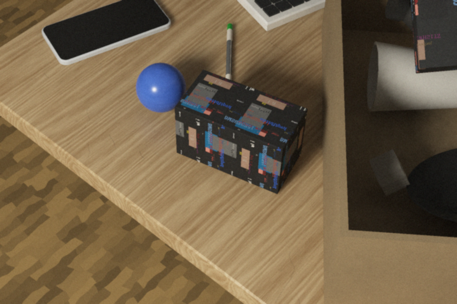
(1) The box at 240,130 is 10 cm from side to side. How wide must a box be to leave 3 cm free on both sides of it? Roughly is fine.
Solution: 16 cm
